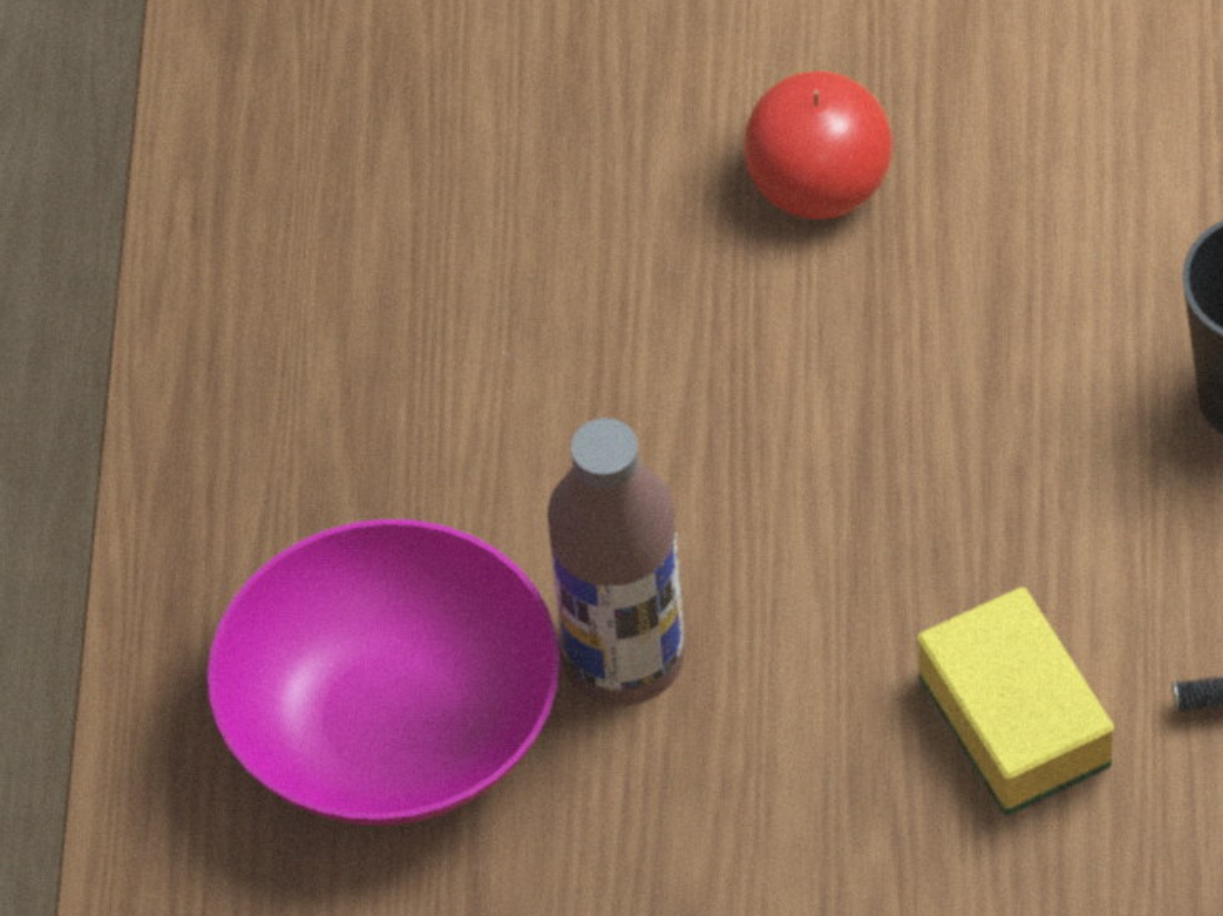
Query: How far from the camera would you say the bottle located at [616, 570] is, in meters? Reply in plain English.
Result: Measured from the camera, the bottle located at [616, 570] is 2.61 m away.
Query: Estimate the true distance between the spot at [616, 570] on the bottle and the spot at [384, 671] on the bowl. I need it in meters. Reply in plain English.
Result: As the crow flies, the spot at [616, 570] on the bottle to the spot at [384, 671] on the bowl is 0.17 m.
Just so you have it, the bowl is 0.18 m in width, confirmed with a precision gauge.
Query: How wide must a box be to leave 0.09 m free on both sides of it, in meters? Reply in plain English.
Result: Going by the figure you gave, it's 0.36 m.
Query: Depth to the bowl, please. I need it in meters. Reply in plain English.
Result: The range from the camera to the bowl is 2.98 m.
